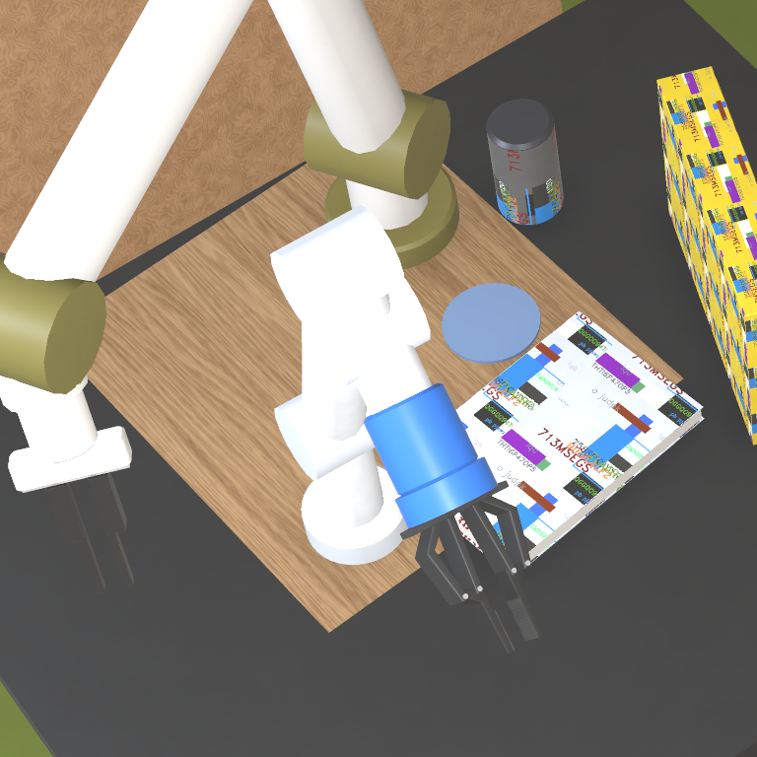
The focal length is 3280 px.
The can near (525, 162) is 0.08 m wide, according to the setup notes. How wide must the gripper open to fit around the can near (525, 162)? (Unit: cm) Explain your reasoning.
True size ≈ 8.0 cm (your figure)
Answer: 8.0 cm
